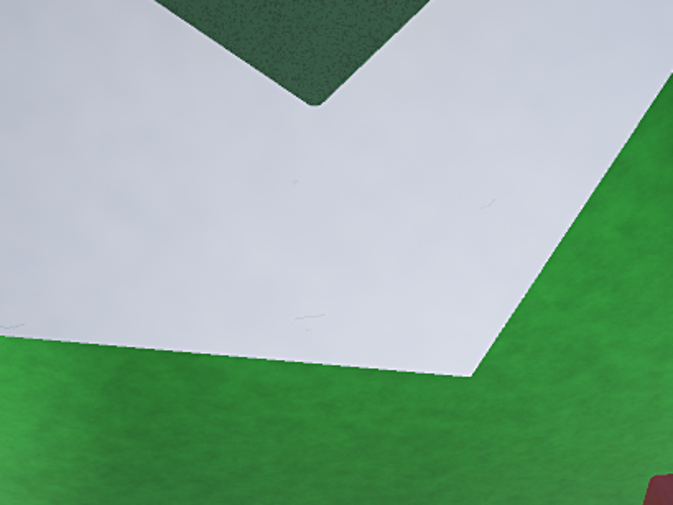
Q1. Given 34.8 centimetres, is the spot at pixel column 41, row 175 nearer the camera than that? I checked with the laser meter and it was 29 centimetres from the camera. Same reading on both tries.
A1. Yes.

